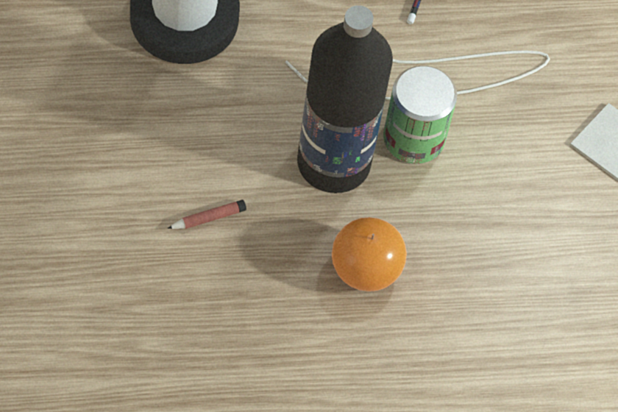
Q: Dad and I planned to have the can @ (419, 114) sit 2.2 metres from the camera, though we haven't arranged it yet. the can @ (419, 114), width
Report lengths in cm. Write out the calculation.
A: Distance from the camera ≈ 232.1 cm
Edges: (388, 107), (450, 122)
Size in the image = sqrt((450 - 388)^2 + (122 - 107)^2) = 64 px
Focal length ≈ 2030 px
Actual size = distance from the camera * size in the image / focal length = 232.1 * 64 / 2030 = 7.3 cm
